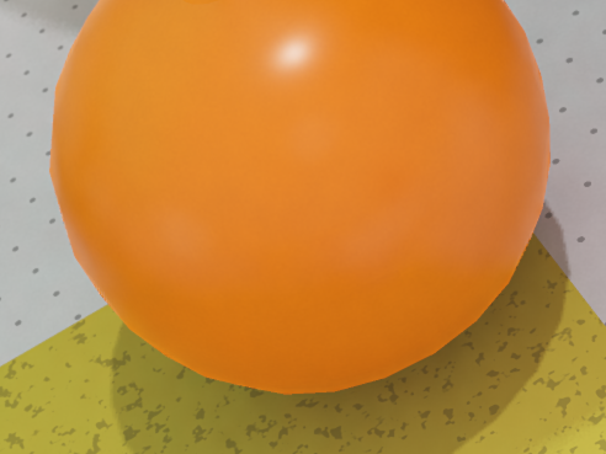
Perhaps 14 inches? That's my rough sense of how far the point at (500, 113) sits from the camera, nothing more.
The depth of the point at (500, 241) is 12.4 inches.
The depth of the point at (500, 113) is 12.2 inches.
